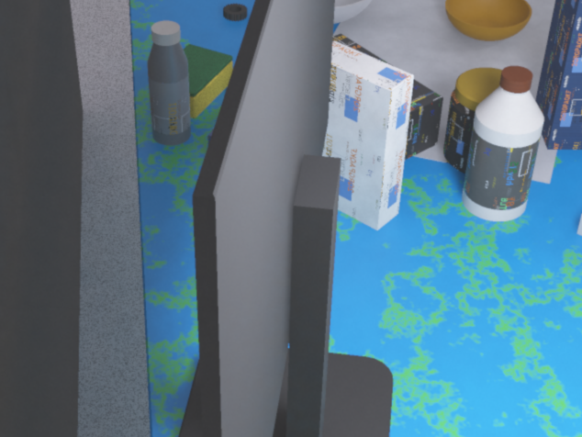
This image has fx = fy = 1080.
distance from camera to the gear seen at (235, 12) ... 56 in
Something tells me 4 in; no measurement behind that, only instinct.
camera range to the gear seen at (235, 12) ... 56 in
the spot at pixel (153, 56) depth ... 45 in
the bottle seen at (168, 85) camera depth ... 45 in
